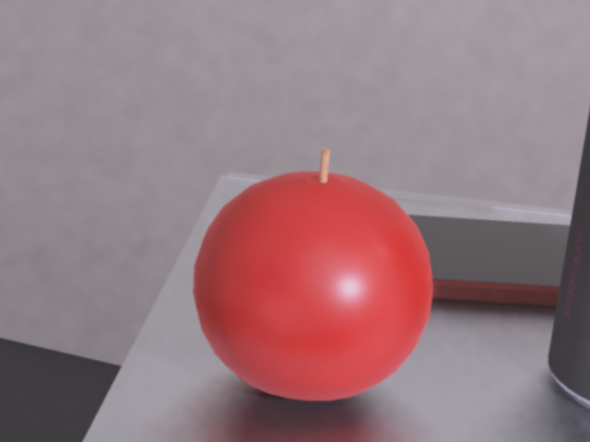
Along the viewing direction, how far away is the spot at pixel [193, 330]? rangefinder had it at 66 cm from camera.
66 cm
